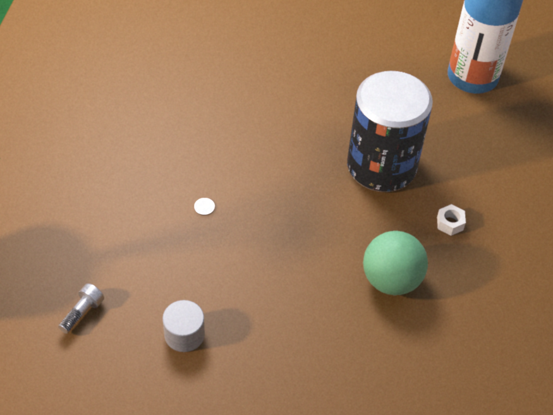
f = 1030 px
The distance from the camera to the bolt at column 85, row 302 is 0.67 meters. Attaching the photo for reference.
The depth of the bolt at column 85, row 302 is 0.67 meters.
